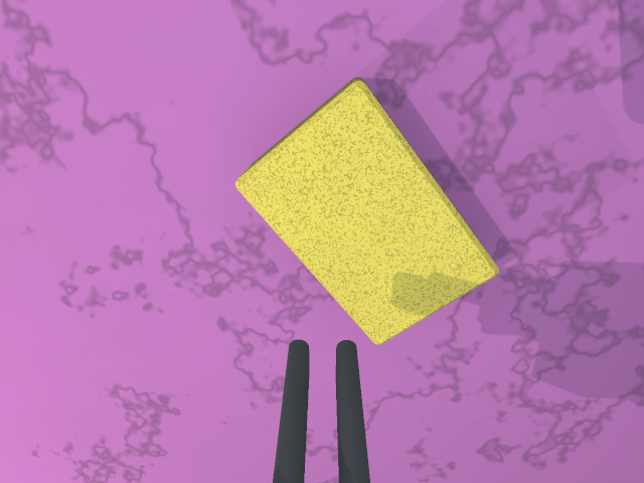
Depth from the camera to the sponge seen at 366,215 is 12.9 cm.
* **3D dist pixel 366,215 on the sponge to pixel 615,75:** 8.4 cm
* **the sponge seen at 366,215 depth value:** 12.9 cm
